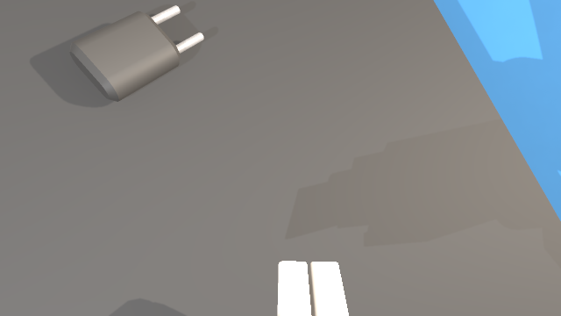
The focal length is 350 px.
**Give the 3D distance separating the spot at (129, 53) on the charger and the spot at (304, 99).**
0.097 metres

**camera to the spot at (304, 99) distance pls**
0.209 metres

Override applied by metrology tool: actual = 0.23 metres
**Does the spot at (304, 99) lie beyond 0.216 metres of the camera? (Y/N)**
Y

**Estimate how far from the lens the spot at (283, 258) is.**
0.193 metres

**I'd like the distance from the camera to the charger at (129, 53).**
0.178 metres

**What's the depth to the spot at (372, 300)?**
0.204 metres

